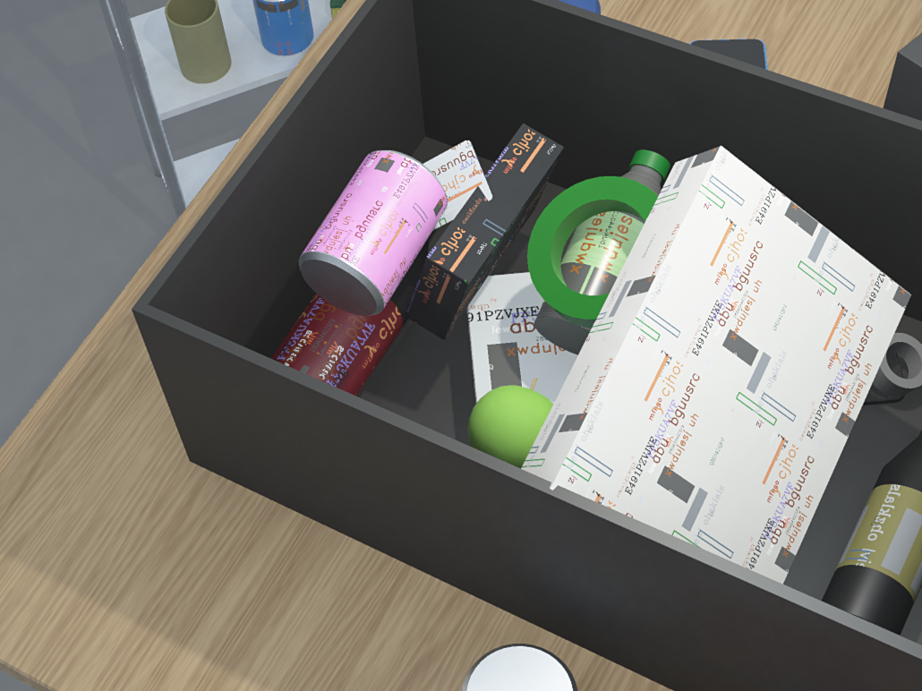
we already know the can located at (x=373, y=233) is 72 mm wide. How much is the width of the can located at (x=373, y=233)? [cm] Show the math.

Real size: about 7.2 cm, as given
No estimate is needed, so the answer is 7.2 cm.
